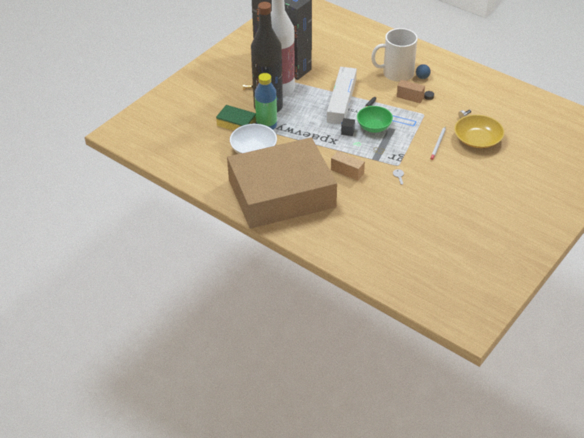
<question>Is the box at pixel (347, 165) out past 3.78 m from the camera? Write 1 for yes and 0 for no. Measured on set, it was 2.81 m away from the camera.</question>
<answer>0</answer>
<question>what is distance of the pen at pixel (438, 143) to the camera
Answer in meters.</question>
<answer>The camera is 2.92 m from the pen at pixel (438, 143).</answer>
